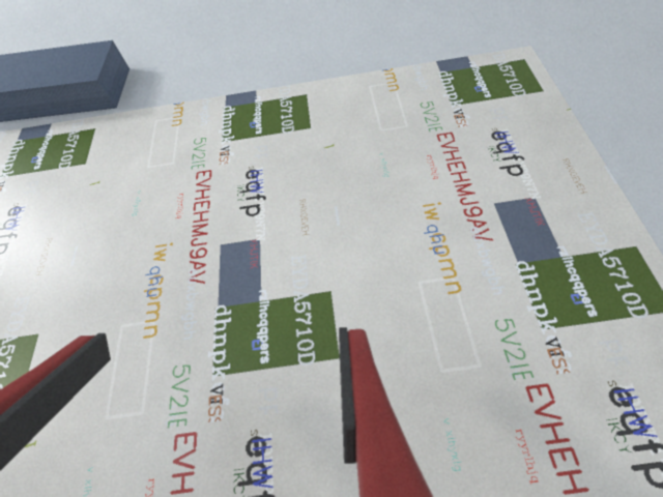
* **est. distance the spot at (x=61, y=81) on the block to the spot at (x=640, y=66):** 29.8 cm.
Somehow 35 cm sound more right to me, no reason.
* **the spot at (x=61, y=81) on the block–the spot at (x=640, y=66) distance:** 29.8 cm.
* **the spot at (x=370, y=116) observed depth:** 20 cm.
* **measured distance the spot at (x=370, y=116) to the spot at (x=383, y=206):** 5.6 cm.
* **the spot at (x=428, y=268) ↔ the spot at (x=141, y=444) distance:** 11.8 cm.
